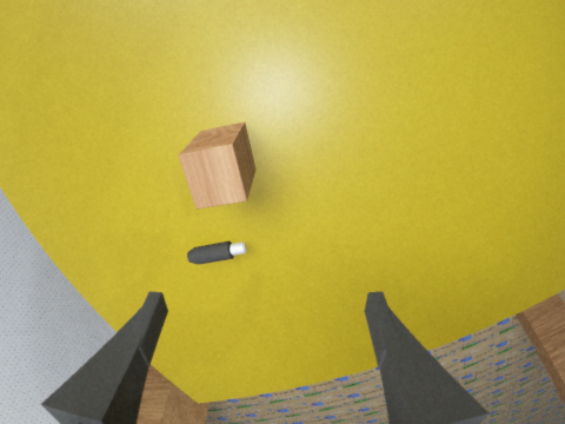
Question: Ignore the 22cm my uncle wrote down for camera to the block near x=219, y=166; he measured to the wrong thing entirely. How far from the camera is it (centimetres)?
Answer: 20cm.

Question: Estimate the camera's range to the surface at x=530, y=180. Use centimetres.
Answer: 25cm.

